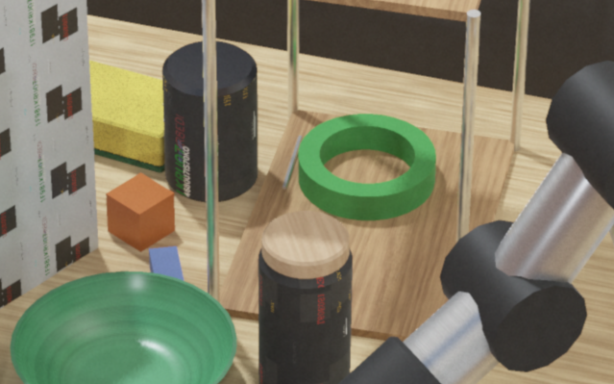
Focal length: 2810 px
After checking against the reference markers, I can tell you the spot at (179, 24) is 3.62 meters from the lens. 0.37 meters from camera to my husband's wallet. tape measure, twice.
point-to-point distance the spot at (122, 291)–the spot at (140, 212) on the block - 0.12 meters.
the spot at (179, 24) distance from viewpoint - 3.62 meters.
